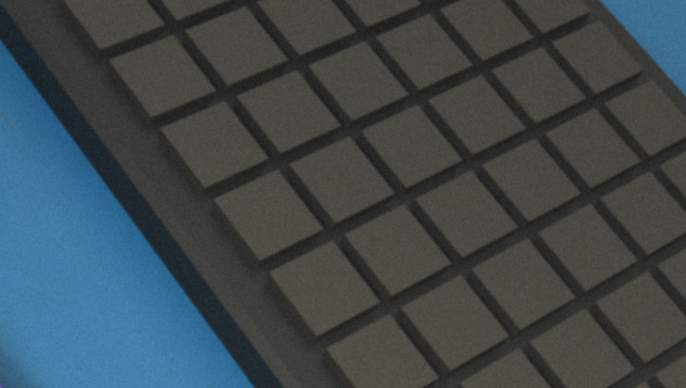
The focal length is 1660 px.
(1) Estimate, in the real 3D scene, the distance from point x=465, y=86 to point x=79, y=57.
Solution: ~8.3 cm
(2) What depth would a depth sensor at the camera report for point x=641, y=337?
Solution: ~33.6 cm
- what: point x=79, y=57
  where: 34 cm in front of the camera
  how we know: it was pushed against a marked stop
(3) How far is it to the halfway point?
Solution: 17 cm
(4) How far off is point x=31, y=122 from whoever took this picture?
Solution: ~34.5 cm
